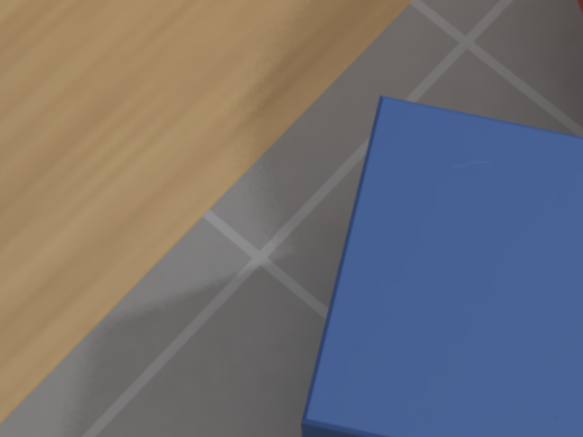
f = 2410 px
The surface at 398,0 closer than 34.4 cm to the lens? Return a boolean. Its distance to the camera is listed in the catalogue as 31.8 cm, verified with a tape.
true
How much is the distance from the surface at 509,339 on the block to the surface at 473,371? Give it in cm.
0.5
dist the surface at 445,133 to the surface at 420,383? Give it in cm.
2.9
